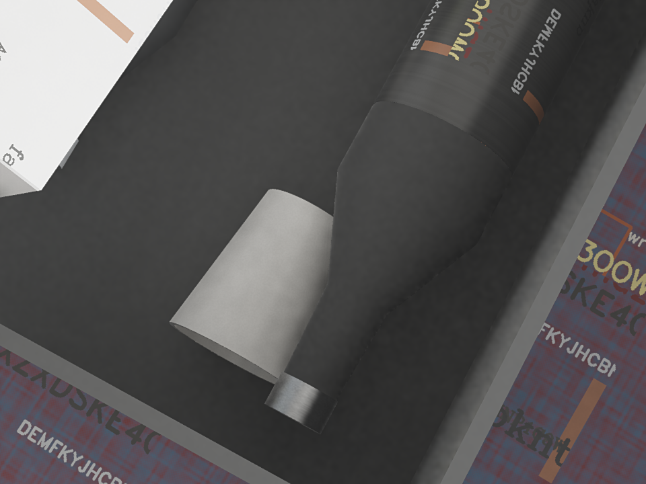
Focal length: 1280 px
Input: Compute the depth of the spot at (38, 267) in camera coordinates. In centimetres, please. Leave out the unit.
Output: 67.6
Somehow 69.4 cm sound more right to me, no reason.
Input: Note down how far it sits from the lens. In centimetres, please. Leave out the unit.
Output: 67.6
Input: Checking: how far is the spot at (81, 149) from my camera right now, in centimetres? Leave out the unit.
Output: 69
